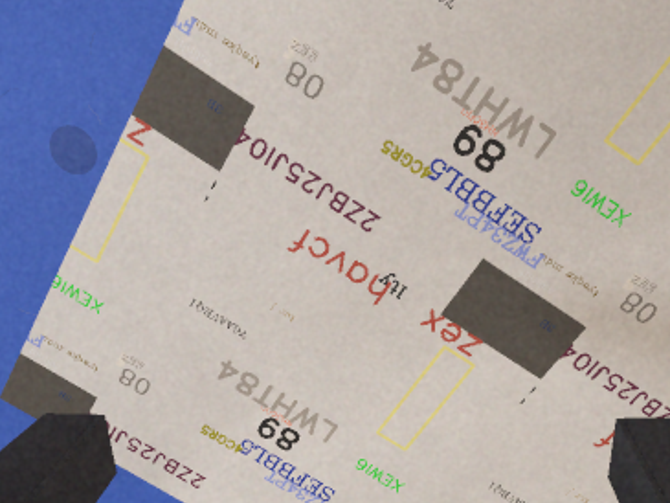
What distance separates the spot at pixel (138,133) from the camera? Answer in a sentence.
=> The spot at pixel (138,133) sits 18.6 centimetres from the camera.
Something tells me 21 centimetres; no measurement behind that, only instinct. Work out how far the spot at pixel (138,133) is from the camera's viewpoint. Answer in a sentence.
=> The z-distance from the camera to the spot at pixel (138,133) is 18.6 centimetres.
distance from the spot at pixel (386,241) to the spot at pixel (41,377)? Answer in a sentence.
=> In the real scene, the spot at pixel (386,241) and the spot at pixel (41,377) are separated by 13 centimetres, point to point.
